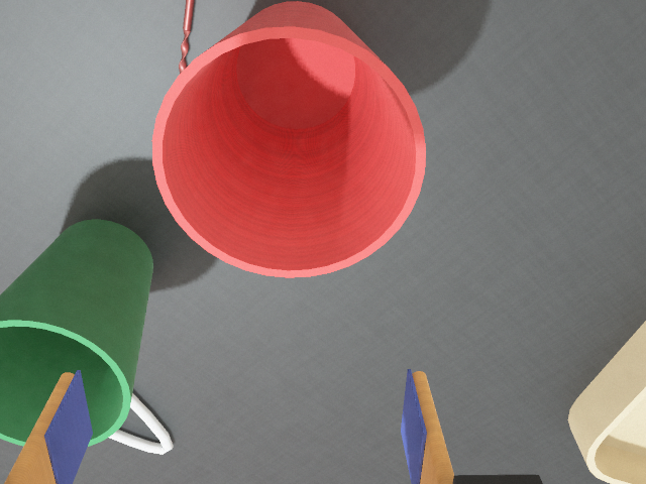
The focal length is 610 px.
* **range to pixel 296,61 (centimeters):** 26
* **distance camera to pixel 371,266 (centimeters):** 33
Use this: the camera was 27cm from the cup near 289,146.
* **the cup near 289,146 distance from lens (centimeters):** 27
